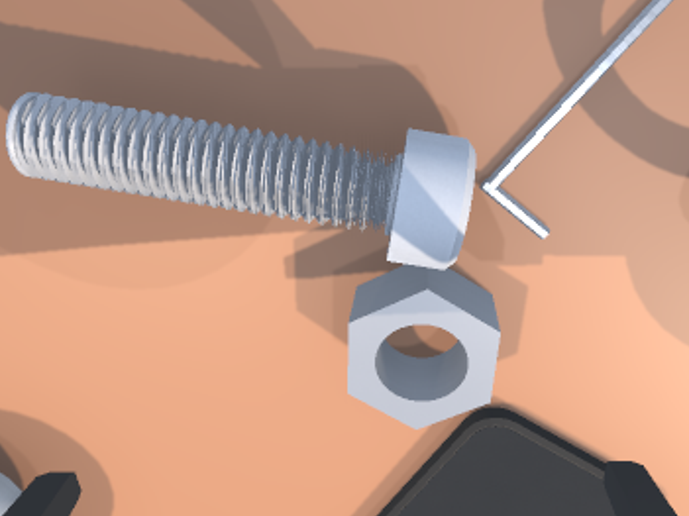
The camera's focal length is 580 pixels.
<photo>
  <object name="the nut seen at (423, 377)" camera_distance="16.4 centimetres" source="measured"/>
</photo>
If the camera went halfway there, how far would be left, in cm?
8.2 centimetres
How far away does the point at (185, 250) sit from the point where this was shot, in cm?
16.7 centimetres
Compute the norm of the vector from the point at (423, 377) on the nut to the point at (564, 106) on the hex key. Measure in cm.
8.2 centimetres
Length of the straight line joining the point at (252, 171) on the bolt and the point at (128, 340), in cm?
8.3 centimetres
